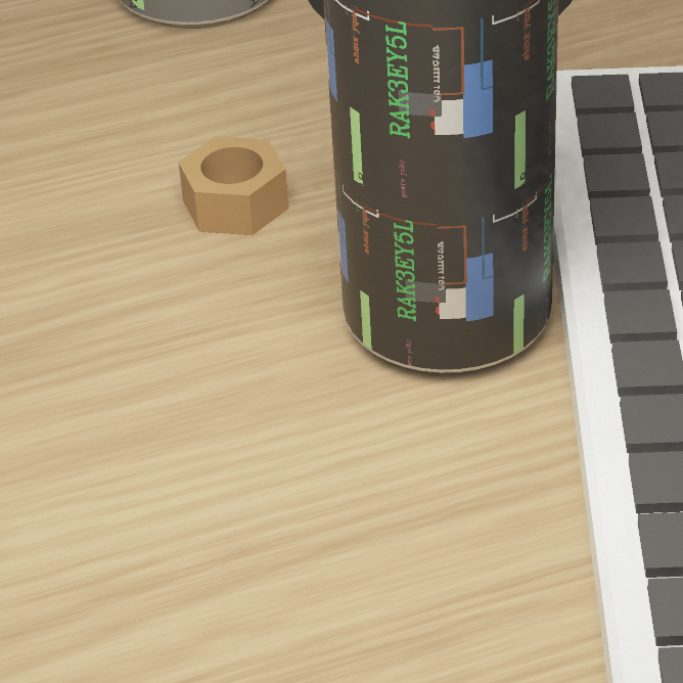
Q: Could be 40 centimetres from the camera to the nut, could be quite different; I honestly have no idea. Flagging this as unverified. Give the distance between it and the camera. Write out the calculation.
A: True size ≈ 2.8 cm
Endpoints: (182, 189), (286, 181)
Apparent size = √((286 - 182)² + (189 - 181)²) = 104 px
Focal length ≈ 2080 px
Depth = focal length · true size / apparent size = 2080 · 2.8 / 104 = 56.0 cm
